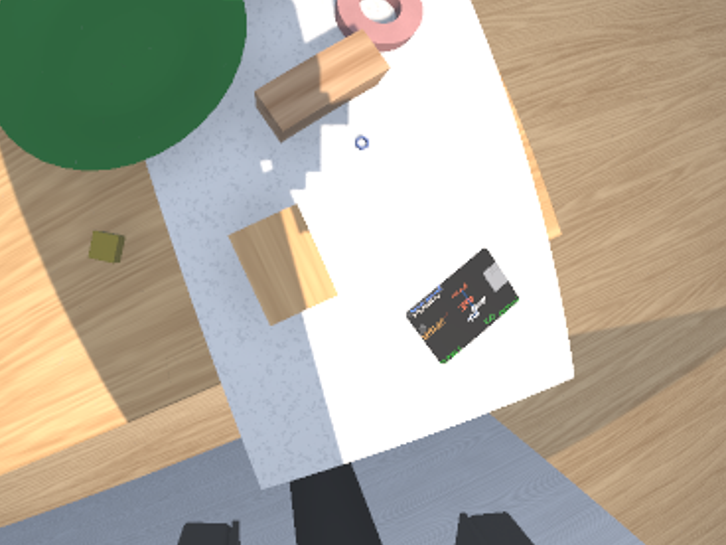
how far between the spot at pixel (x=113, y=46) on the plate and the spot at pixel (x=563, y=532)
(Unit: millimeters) 657 mm
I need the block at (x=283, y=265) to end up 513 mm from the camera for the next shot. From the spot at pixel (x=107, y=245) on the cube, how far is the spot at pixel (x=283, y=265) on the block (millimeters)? 136 mm
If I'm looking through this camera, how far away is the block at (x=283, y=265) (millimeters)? 314 mm
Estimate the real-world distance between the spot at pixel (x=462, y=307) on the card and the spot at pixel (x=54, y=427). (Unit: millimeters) 346 mm
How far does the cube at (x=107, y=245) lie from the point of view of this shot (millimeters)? 342 mm
